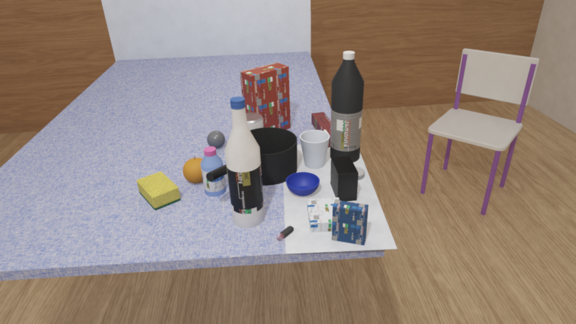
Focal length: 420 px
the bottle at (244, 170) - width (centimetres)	7.2
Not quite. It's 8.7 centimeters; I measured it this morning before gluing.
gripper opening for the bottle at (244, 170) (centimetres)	8.7
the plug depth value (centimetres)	111
